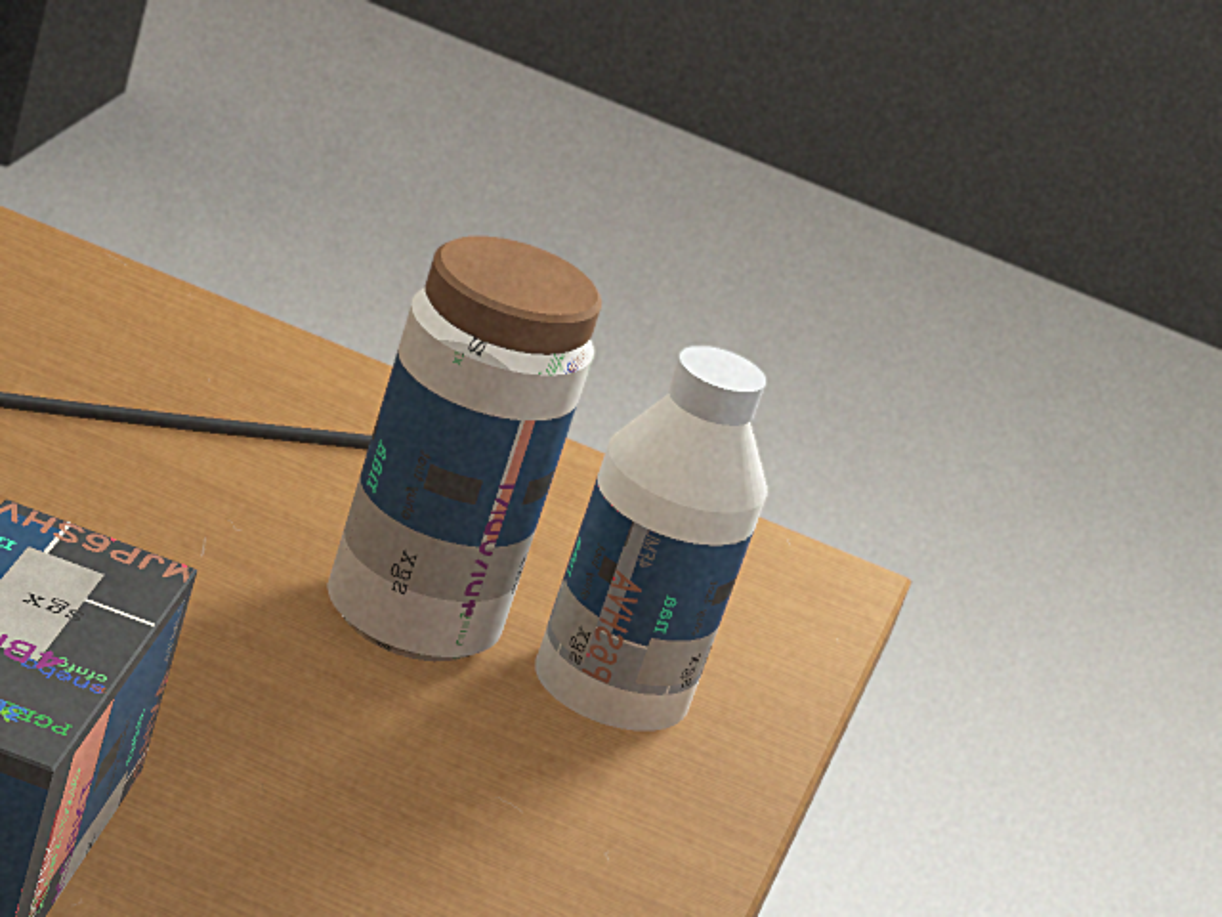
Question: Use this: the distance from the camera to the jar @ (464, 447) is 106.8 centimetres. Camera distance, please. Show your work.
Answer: Distance from the camera = 106.8 cm (as stated)
No estimate is needed, so the answer is 106.8 cm.
